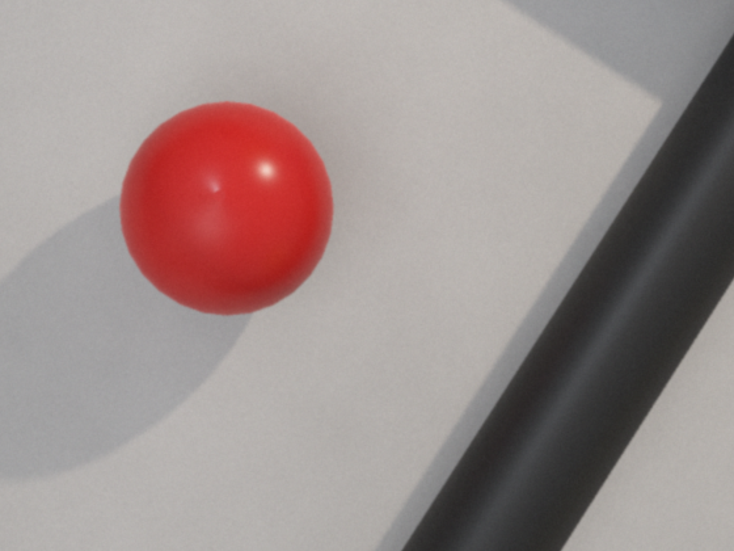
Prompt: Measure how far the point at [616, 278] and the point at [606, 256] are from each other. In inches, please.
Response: That's roughly 0.2 in.

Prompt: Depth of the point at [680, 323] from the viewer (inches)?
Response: It's 11.4 in away.

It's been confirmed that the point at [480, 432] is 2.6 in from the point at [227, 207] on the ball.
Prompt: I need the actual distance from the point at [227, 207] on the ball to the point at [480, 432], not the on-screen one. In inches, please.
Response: 2.6 in

